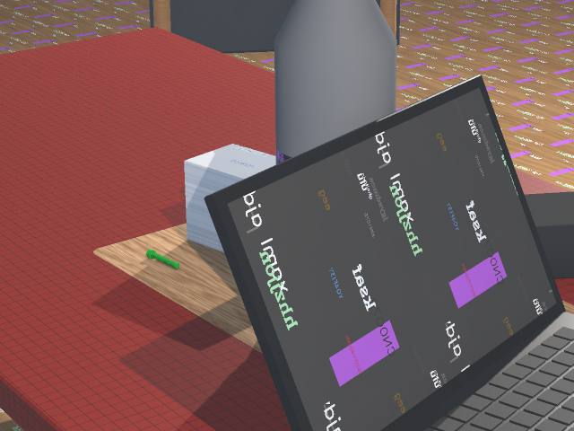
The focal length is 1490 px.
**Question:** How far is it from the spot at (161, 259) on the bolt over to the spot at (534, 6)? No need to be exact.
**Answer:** 421 centimetres.

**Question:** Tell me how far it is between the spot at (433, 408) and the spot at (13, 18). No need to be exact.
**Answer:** 441 centimetres.

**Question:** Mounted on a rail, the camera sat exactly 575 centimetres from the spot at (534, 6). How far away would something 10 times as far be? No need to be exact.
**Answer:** 5750 centimetres.

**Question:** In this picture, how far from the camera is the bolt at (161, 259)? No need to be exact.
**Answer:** 139 centimetres.

